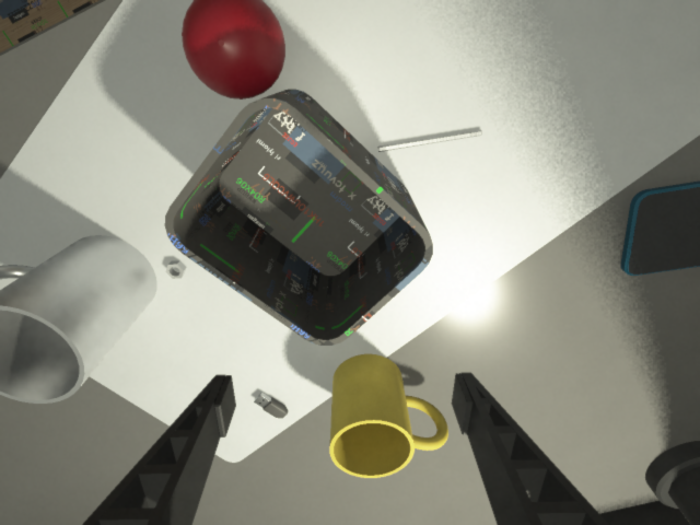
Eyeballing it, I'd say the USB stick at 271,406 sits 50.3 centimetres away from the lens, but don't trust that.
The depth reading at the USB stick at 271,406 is 37.8 centimetres.
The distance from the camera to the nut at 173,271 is 32 centimetres.
